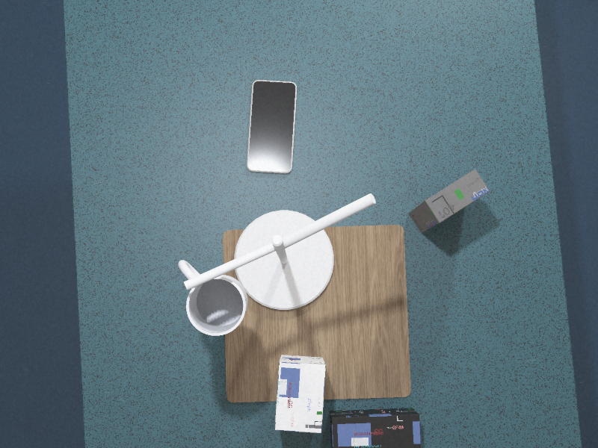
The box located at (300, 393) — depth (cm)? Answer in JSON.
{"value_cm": 112.7}
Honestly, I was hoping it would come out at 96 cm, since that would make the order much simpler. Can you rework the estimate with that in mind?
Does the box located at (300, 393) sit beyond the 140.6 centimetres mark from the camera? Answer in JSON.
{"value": false}
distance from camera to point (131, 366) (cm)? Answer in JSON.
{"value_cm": 128.3}
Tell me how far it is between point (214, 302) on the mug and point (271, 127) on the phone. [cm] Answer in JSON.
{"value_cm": 37.3}
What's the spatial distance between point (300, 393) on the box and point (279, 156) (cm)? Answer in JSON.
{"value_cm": 39.4}
